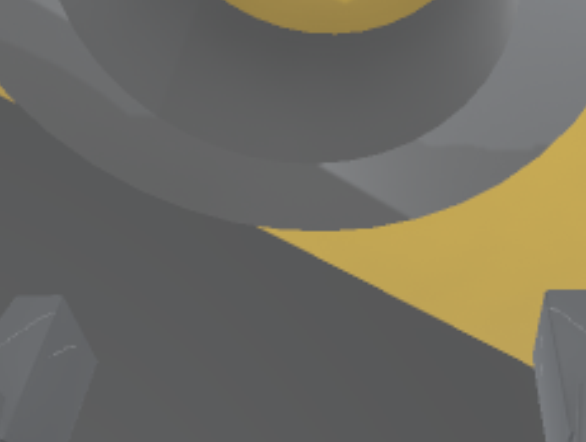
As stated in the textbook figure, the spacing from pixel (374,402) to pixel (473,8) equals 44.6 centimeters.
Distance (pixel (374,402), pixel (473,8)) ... 44.6 centimeters
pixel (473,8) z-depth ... 14.4 centimeters
